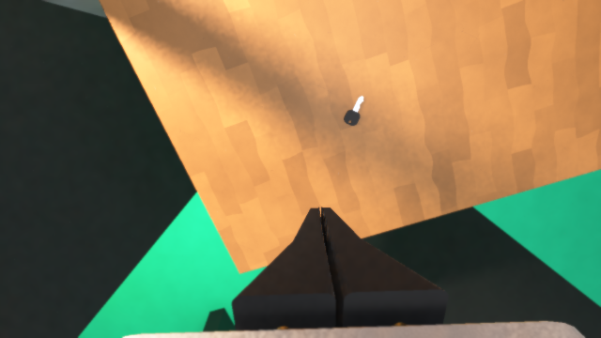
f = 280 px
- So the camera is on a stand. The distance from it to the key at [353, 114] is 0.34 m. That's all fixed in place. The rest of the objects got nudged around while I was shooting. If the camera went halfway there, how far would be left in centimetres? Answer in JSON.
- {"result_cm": 17}
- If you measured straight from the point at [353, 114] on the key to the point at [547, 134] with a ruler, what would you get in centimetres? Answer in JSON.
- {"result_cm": 25.4}
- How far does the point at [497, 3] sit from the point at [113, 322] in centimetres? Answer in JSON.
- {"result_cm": 202}
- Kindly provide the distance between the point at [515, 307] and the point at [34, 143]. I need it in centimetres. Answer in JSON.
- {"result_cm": 95}
